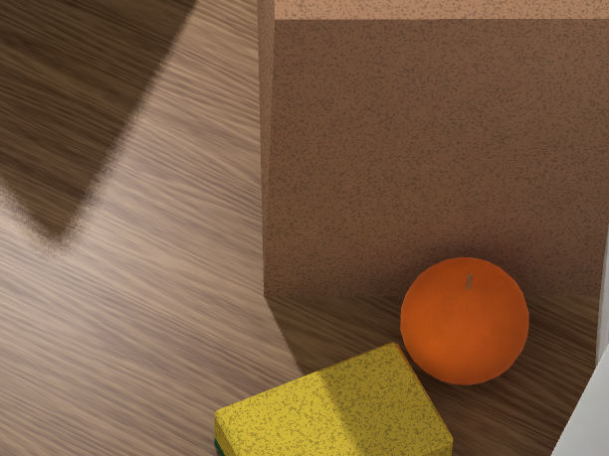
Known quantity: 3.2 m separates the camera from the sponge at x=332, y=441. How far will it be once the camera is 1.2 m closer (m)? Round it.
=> That comes to 2 m.
